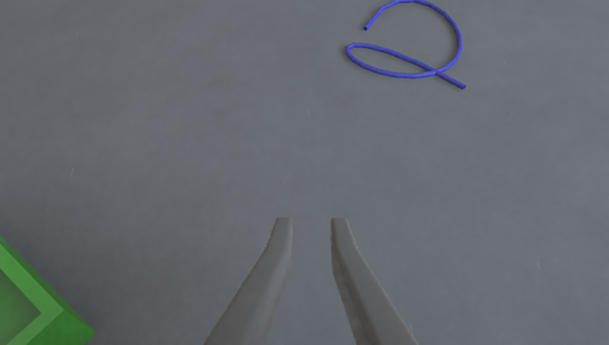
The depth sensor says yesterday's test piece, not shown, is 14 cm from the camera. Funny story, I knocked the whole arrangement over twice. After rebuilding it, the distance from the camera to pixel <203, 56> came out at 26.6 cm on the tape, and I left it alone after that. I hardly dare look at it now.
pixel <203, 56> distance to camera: 26.6 cm
